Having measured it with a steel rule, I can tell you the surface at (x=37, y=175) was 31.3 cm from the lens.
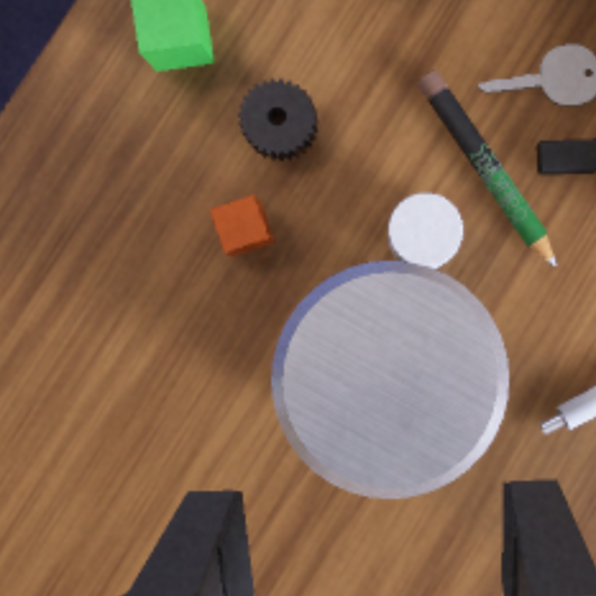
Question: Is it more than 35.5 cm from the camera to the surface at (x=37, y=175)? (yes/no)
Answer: No

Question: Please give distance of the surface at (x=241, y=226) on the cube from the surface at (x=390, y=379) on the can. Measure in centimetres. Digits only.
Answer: 10.3

